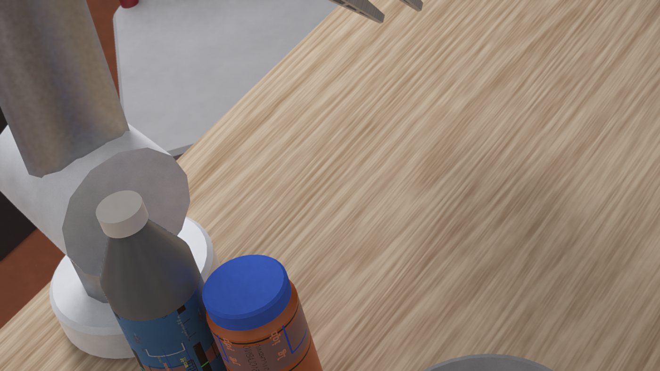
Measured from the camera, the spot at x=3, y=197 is 2.01 m away.
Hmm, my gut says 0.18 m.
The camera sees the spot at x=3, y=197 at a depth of 2.01 m.
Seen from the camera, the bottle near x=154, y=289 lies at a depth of 0.72 m.
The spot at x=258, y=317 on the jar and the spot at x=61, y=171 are 0.18 m apart.
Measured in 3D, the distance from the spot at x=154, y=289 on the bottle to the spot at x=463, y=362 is 0.21 m.
